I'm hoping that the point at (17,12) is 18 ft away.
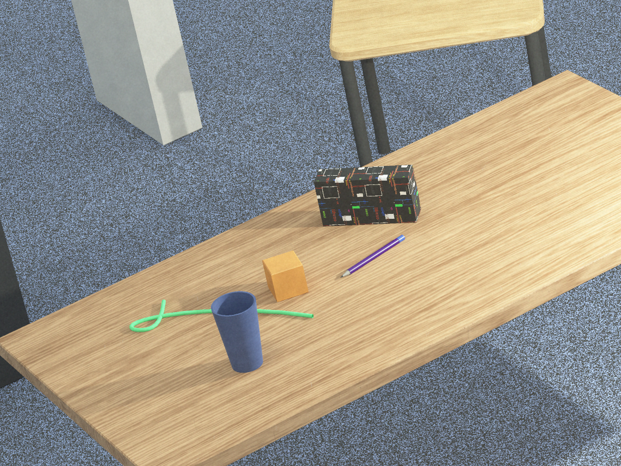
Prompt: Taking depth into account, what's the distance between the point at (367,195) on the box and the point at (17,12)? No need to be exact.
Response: 9 ft

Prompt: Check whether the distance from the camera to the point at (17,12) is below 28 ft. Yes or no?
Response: Yes

